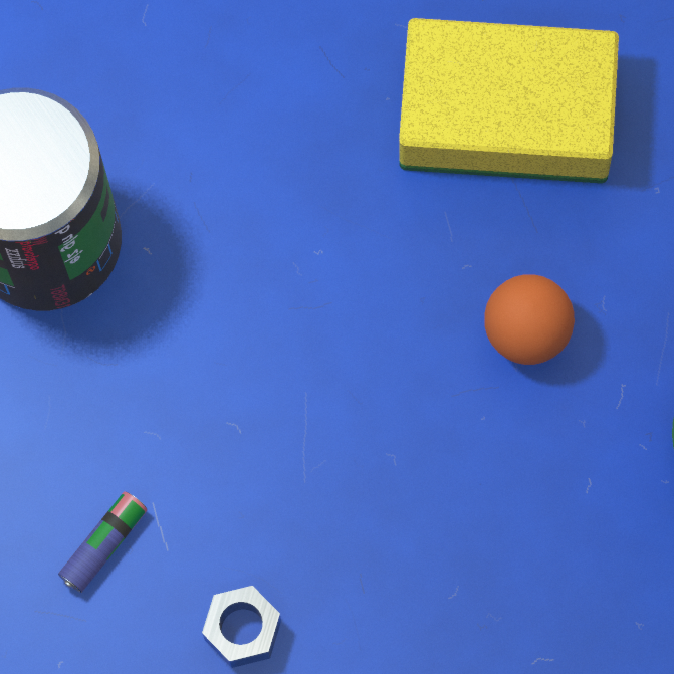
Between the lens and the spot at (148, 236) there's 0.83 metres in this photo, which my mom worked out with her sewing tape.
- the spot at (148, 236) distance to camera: 0.83 metres.
